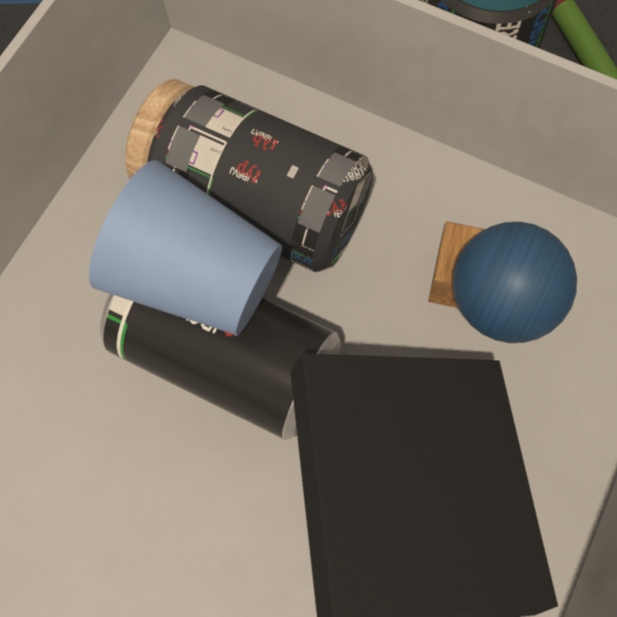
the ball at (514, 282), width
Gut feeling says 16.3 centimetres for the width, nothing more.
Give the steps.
Distance ≈ 44.6 cm
Opposite edges: (453, 282), (576, 282)
Apparent span = 576 - 453 = 123 px
Focal length ≈ 860 px
Real span = distance * apparent span / focal length = 44.6 * 123 / 860 = 6.4 cm
